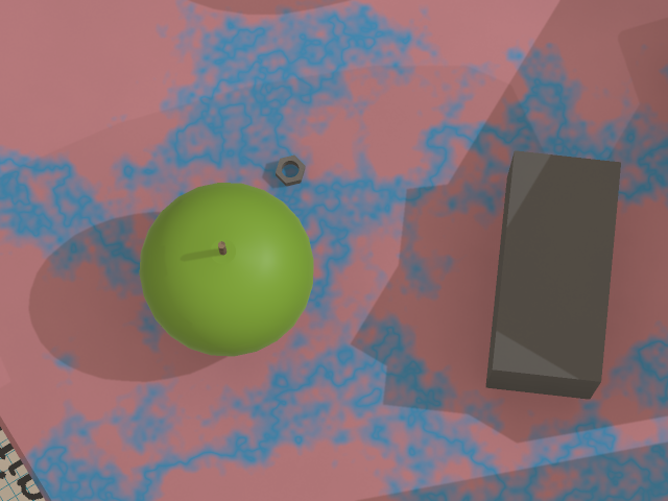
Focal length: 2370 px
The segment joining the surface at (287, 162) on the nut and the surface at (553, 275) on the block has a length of 111 mm.
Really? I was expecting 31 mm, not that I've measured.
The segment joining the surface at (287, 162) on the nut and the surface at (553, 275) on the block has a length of 111 mm.
